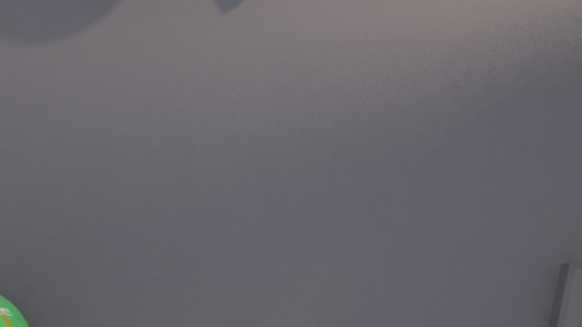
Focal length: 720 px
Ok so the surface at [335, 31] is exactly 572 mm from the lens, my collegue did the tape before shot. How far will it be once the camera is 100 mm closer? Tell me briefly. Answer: Going by the figure you gave, it's 472 mm.
